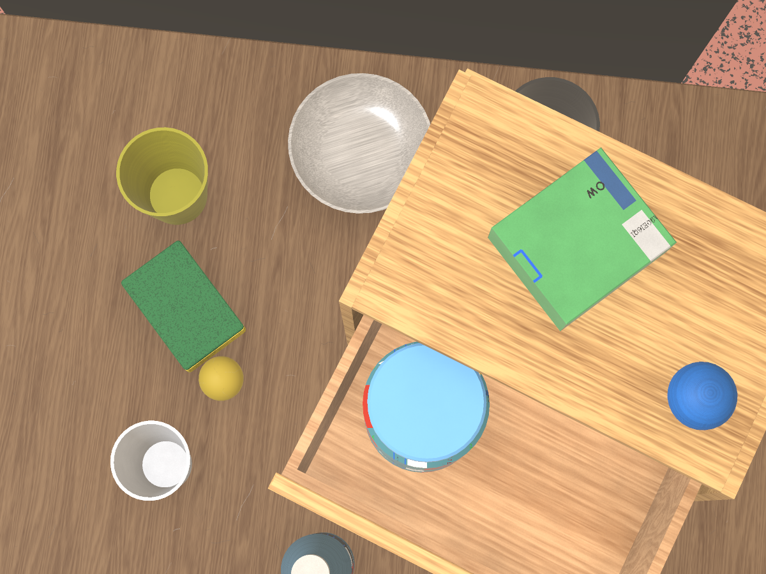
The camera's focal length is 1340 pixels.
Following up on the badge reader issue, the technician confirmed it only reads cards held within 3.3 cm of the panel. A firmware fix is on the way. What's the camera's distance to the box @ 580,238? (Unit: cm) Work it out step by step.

Real span ≈ 9.5 cm
Edges: (522, 282), (638, 195)
Span in the image = √((638 − 522)² + (282 − 195)²) = 145 px
Distance from the camera = focal length × real span / span in the image = 1340 × 9.5 / 145 = 87.8 cm
